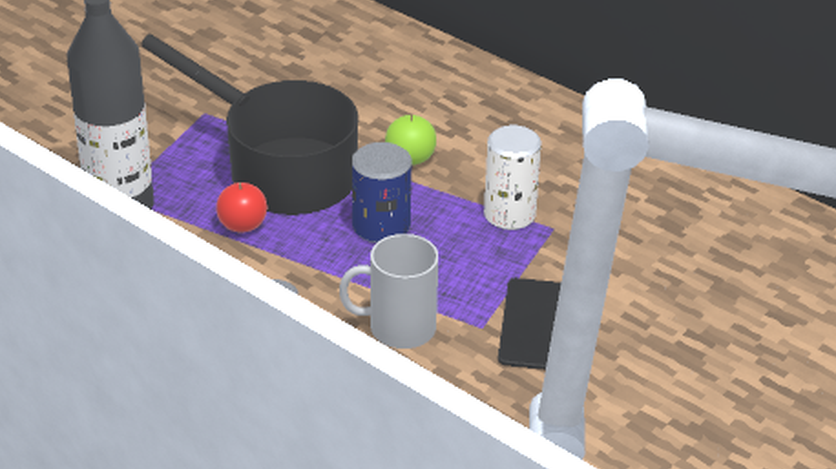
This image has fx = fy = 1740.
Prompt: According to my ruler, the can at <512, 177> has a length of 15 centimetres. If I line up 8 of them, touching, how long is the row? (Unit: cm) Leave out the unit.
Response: 120

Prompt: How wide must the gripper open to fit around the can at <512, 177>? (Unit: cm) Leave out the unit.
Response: 7

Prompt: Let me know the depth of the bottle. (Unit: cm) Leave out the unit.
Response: 240

